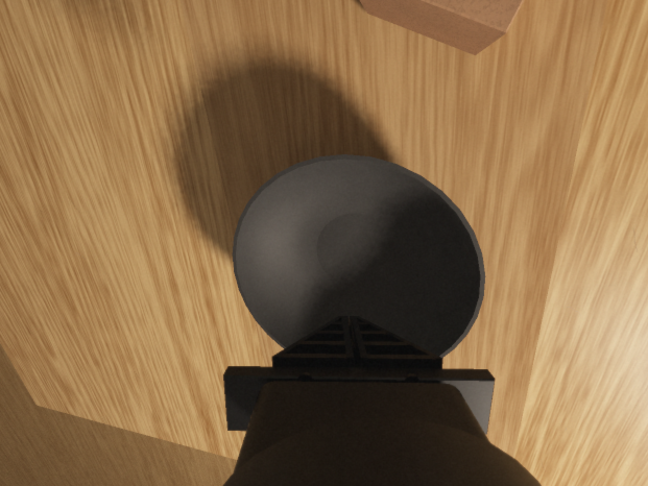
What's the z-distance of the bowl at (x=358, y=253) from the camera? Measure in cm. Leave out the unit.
28
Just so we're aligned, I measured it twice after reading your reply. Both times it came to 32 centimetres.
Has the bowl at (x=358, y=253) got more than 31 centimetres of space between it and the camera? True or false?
True.
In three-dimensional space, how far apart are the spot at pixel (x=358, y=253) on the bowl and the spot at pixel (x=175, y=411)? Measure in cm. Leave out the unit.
45
